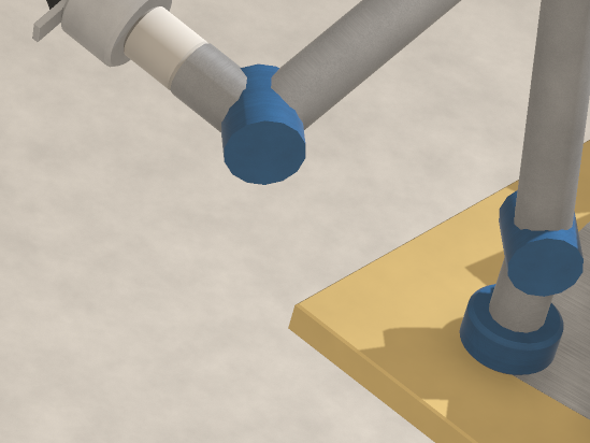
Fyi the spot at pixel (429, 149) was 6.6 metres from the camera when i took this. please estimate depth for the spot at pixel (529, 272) 4.77 metres from the camera.
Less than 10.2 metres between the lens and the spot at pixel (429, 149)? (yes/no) yes
